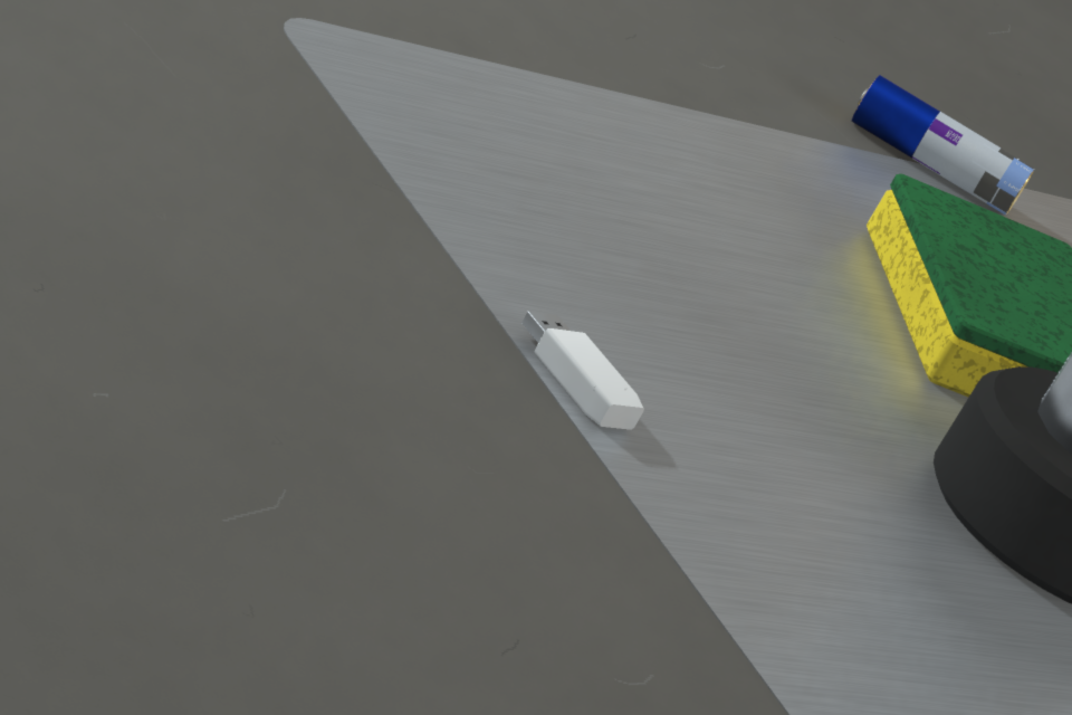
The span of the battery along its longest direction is 7.1 cm.
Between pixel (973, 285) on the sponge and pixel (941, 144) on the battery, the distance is 16.2 cm.
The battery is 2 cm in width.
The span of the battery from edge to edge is 2 cm.
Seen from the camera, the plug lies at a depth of 97.1 cm.
